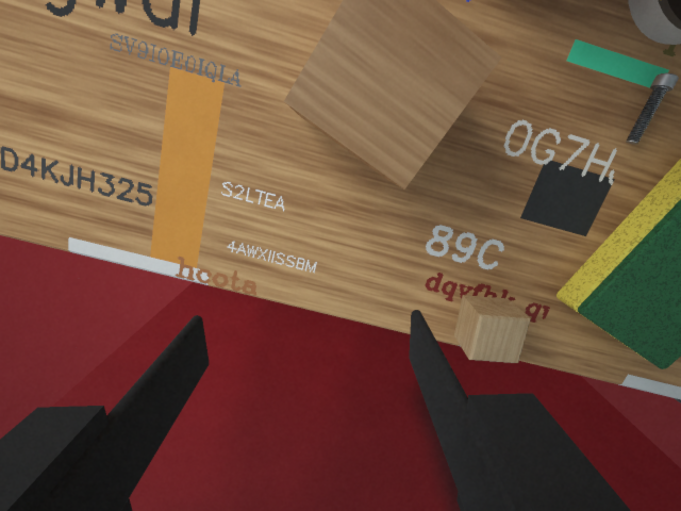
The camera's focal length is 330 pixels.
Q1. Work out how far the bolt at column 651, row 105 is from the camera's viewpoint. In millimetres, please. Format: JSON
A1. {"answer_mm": 173}

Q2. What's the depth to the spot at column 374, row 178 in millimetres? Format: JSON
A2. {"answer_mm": 191}

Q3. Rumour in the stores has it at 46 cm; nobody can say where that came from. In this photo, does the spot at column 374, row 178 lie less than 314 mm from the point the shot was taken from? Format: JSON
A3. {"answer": true}

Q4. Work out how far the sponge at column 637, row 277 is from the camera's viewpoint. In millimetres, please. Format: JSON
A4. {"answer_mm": 181}

